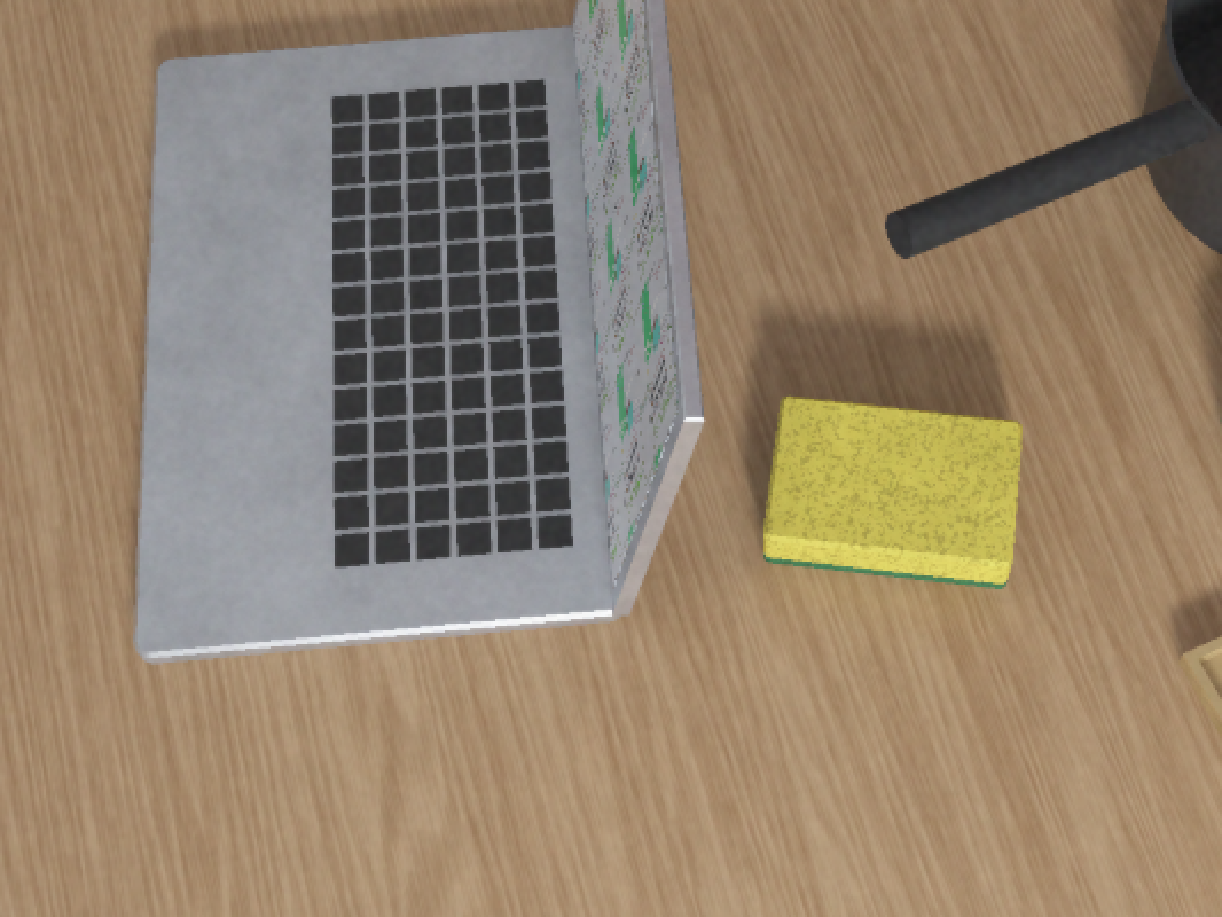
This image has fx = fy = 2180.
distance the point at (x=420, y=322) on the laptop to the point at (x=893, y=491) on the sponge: 25 centimeters
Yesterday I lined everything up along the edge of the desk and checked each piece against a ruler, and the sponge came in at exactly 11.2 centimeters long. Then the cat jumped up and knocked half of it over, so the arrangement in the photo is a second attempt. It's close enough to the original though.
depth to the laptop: 107.1 centimeters
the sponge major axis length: 11.2 centimeters
